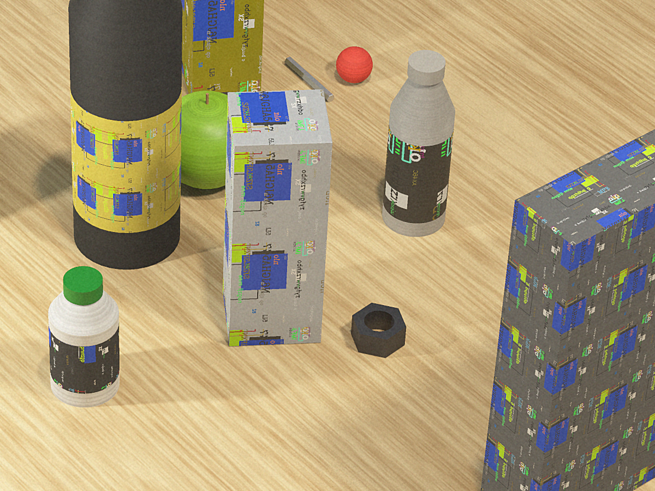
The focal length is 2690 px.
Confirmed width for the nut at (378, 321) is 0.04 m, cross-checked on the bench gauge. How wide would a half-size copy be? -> 0.02 m
